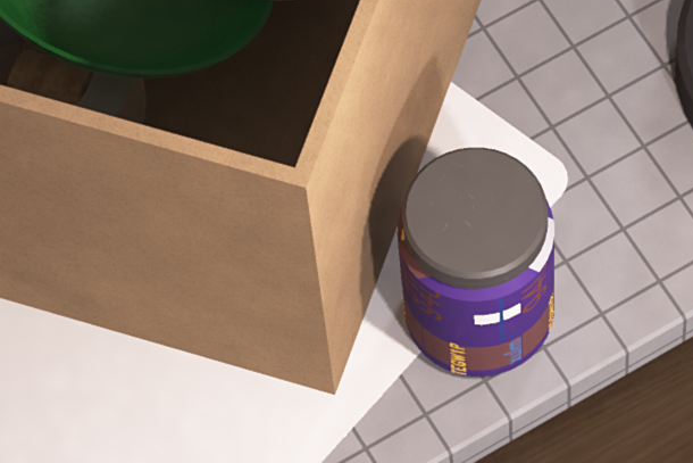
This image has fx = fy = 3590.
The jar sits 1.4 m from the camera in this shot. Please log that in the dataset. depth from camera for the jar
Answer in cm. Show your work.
Distance from the camera = 140.0 cm (your figure)
Answer: 140.0 cm
